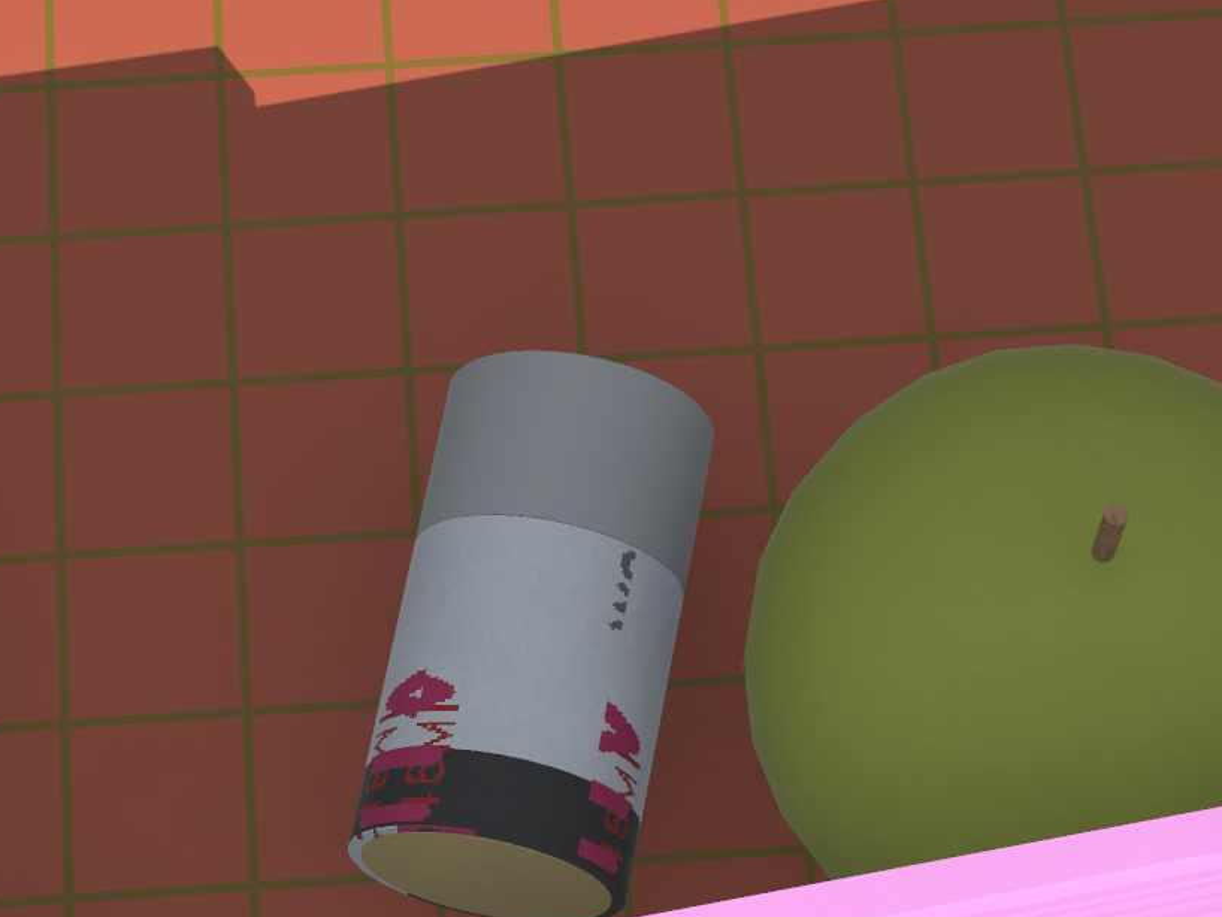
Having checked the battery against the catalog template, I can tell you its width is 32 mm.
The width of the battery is 32 mm.
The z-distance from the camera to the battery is 425 mm.
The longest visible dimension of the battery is 67 mm.
